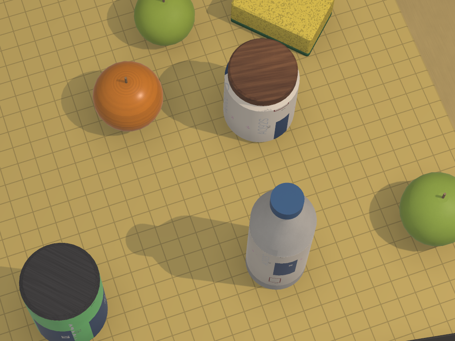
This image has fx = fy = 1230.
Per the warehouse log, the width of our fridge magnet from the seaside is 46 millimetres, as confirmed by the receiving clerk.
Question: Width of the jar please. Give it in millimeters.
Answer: Roughly 73 millimetres

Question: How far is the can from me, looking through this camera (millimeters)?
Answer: Roughly 1122 millimetres

